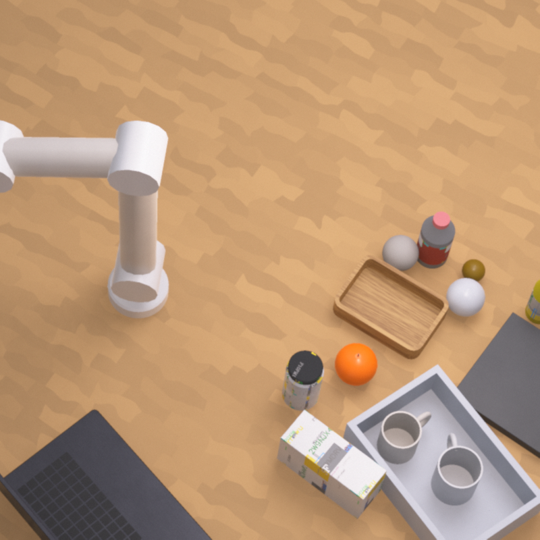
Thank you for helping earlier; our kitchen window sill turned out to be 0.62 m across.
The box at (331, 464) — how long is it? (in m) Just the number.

0.19

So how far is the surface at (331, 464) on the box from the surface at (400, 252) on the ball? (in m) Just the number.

0.45

